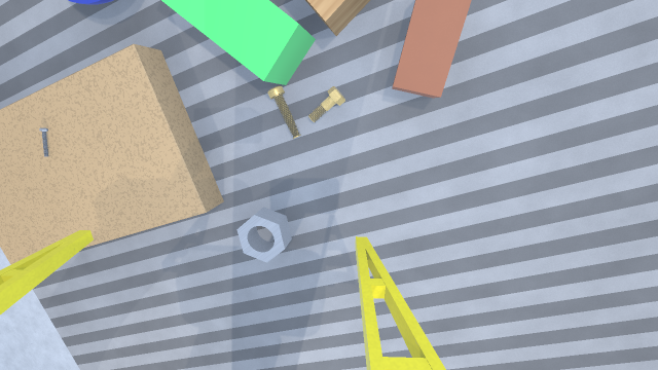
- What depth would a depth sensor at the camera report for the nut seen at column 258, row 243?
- The depth is 0.268 m.
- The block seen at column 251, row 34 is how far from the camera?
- About 0.187 m from the camera.
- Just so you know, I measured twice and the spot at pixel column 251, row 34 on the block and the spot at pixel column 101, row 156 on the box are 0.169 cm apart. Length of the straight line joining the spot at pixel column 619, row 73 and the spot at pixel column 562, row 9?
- Close to 0.056 m.
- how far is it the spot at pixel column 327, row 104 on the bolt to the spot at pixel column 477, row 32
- approx 0.113 m
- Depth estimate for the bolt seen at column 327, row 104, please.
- I'd say 0.225 m.
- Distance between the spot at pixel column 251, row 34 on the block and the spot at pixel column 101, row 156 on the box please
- That 0.169 cm doesn't fit this picture. I'd estimate 0.169 m.
